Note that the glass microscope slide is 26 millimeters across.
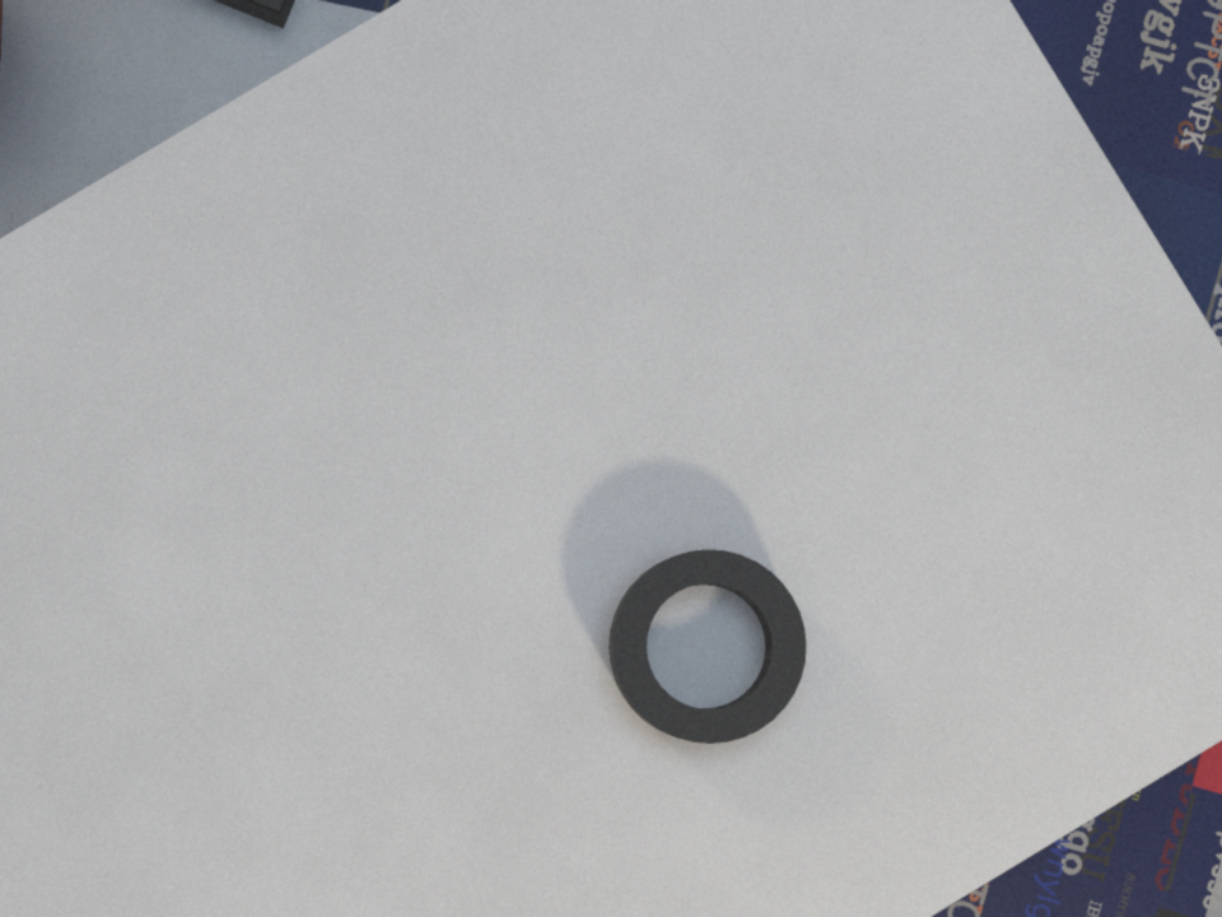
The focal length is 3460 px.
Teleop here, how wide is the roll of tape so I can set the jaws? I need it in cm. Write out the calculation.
Distance ≈ 88.2 cm
Endpoints: (620, 602), (795, 689)
Apparent size = sqrt((795 - 620)^2 + (689 - 602)^2) = 195 px
True size = distance * apparent size / focal length = 88.2 * 195 / 3460 = 5.0 cm
